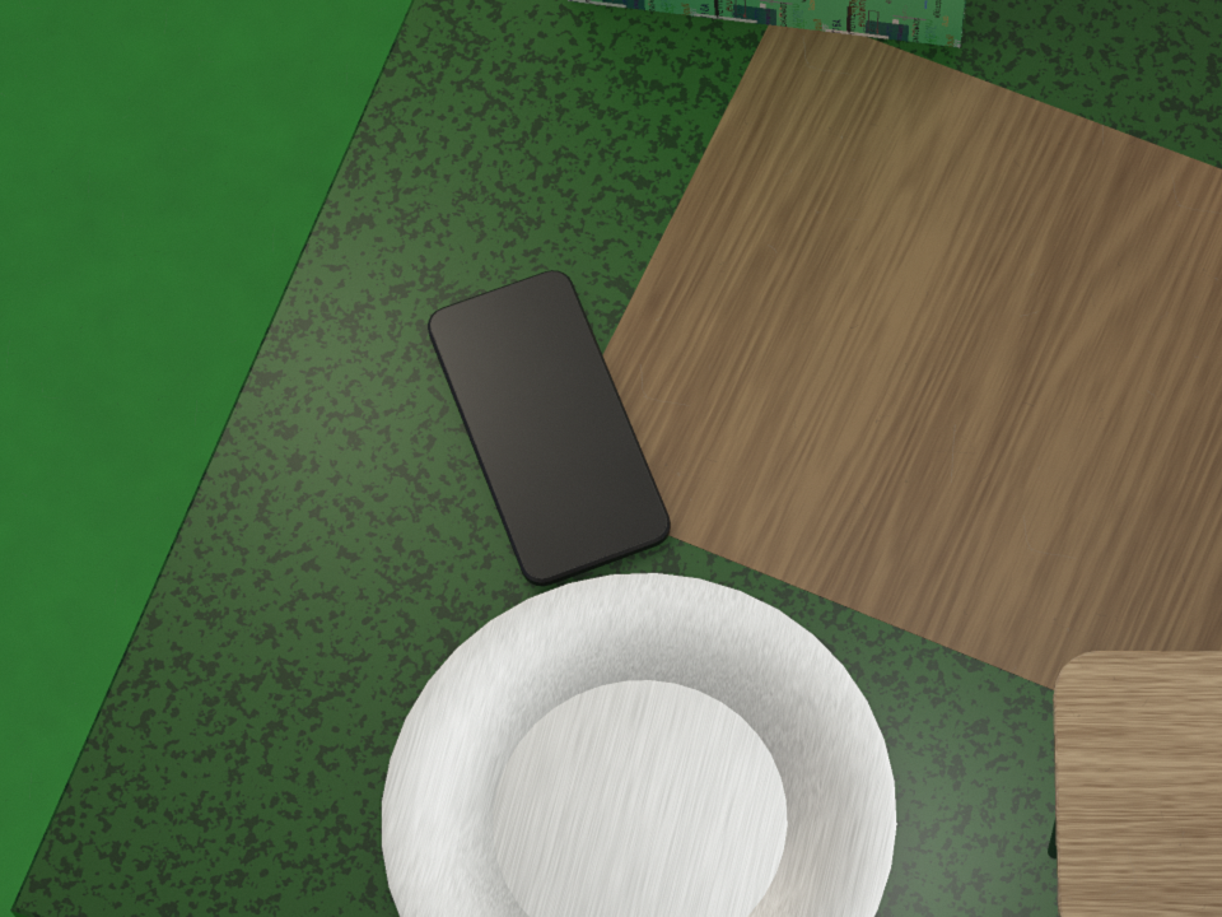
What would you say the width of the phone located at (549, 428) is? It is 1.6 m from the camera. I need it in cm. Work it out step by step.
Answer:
Depth ≈ 160.0 cm (from the question)
Endpoints: (477, 455), (620, 398)
Span in pixels = sqrt((620 - 477)^2 + (455 - 398)^2) = 154 px
Focal length ≈ 3300 px
Actual span = depth * span in pixels / focal length = 160.0 * 154 / 3300 = 7.5 cm
